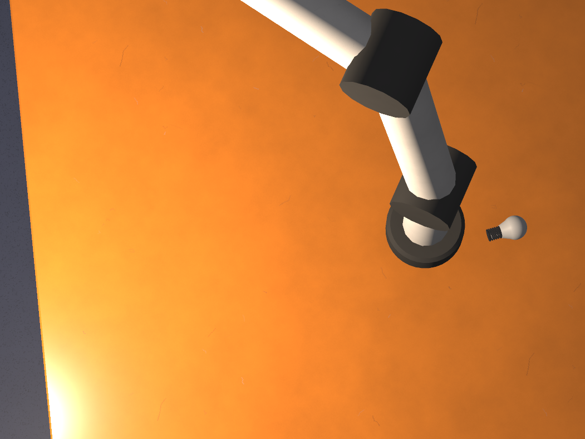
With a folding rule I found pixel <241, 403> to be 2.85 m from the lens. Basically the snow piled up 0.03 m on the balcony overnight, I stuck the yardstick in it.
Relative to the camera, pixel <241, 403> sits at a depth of 2.85 m.
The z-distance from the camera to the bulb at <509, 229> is 2.87 m.
